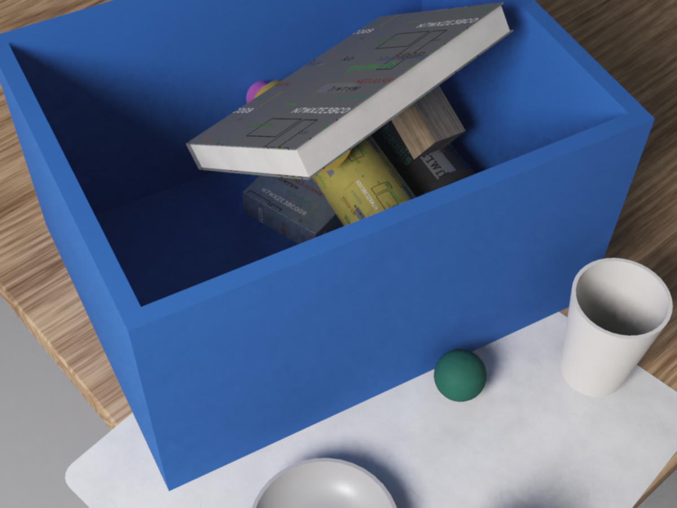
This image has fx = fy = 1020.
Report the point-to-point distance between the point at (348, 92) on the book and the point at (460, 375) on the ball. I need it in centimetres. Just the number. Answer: 24.1
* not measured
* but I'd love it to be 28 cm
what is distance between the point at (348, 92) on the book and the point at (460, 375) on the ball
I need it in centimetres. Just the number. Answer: 24.1
